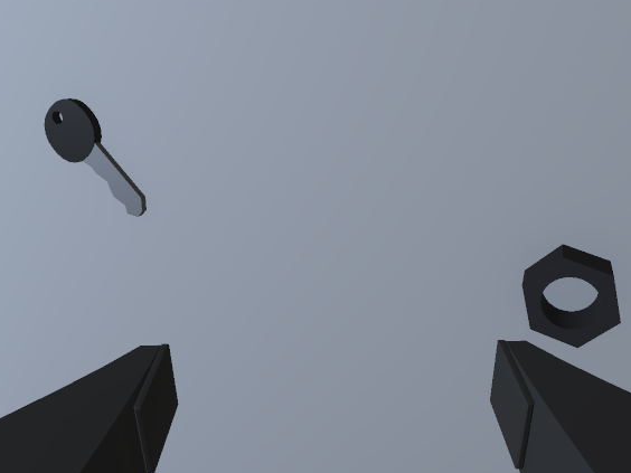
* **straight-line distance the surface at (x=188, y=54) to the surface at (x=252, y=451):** 0.127 metres
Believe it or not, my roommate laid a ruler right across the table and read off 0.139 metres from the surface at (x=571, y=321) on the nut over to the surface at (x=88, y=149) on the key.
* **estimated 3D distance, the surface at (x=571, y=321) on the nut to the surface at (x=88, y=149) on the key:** 0.139 metres
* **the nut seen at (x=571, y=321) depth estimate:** 0.13 metres
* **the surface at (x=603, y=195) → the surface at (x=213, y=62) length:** 0.1 metres
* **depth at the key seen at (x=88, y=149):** 0.172 metres
